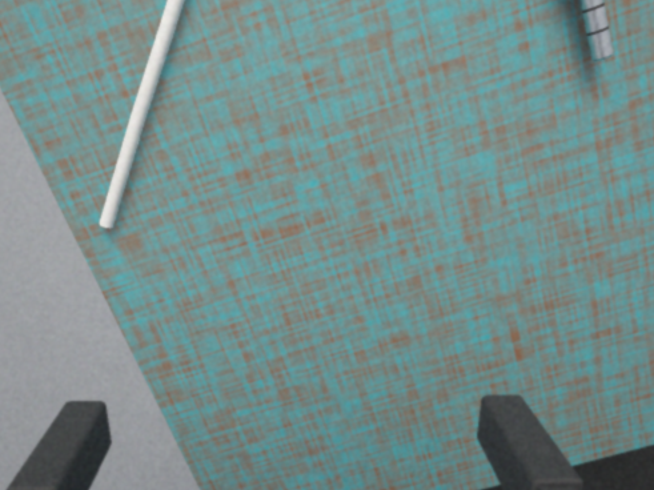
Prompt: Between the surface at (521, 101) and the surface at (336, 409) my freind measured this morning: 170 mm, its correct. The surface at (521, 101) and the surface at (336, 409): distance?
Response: 170 mm.

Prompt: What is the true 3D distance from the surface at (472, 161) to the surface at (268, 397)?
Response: 151 mm.

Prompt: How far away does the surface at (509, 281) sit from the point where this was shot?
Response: 238 mm.

